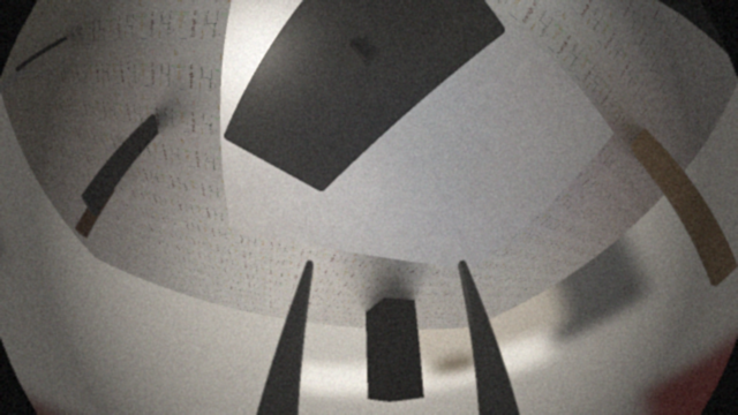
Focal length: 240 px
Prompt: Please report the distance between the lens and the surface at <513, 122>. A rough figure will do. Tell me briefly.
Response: About 16 inches.

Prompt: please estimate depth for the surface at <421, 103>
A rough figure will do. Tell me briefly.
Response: Around 15 inches.

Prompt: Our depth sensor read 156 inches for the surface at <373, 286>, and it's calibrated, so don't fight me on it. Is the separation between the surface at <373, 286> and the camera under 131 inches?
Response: no

